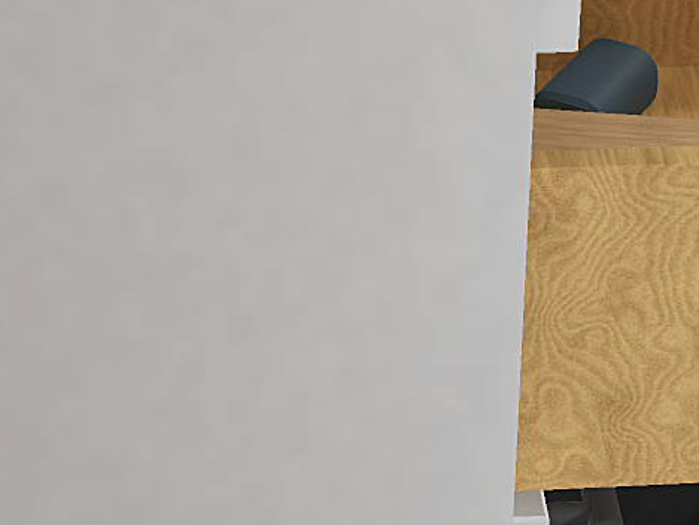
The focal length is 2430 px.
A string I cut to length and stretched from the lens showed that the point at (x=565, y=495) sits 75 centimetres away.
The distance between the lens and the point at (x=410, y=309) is 47.9 centimetres.
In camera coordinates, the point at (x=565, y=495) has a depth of 75 centimetres.
